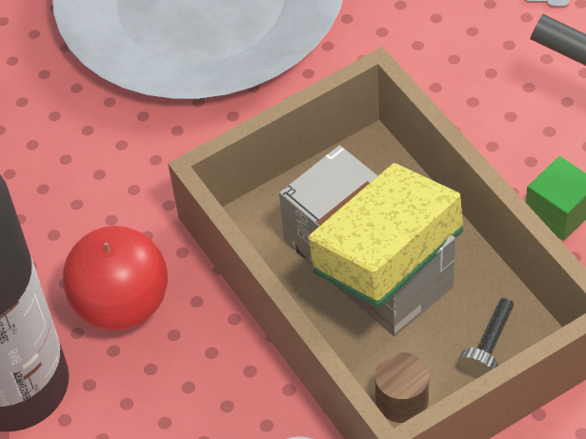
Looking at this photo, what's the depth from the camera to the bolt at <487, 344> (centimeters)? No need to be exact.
126 cm
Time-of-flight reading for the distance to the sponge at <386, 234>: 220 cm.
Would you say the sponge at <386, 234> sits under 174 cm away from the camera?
No
